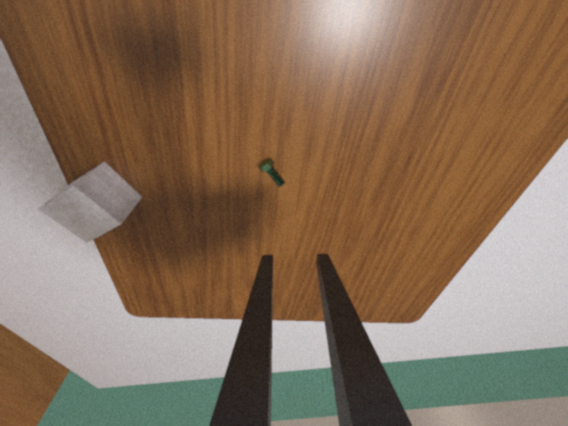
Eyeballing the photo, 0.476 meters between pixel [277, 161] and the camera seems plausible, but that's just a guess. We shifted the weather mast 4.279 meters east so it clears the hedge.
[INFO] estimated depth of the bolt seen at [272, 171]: 0.213 meters
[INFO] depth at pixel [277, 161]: 0.217 meters
